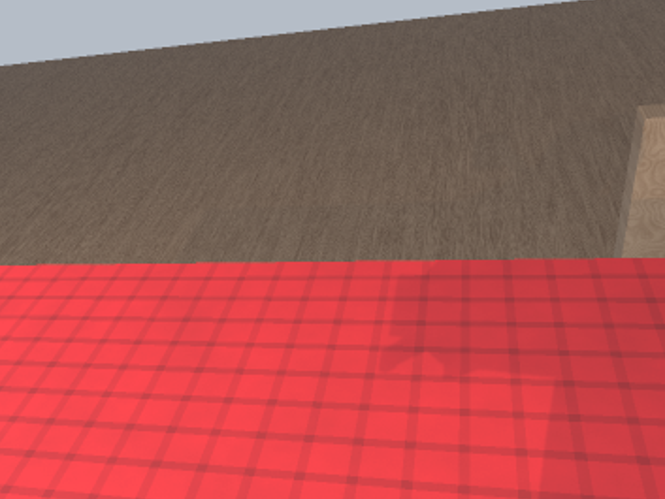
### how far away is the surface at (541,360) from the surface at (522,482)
~8.3 centimetres

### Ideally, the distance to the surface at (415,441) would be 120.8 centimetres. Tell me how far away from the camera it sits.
The camera is 32.1 centimetres from the surface at (415,441).

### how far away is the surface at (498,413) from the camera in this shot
Estimated at 33.3 centimetres.

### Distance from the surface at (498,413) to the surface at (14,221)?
Around 264.1 centimetres.

